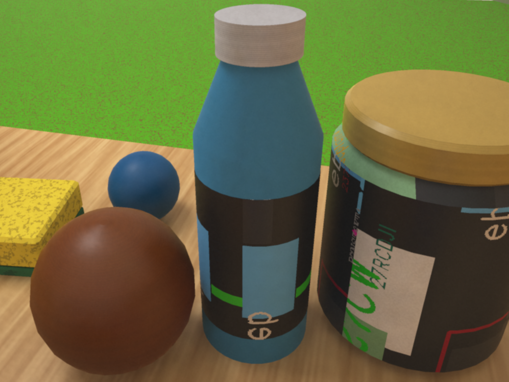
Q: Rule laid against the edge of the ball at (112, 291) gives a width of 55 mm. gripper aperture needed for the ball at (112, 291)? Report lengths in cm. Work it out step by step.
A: Physical size = 5.5 cm (from the question)
Answer: 5.5 cm
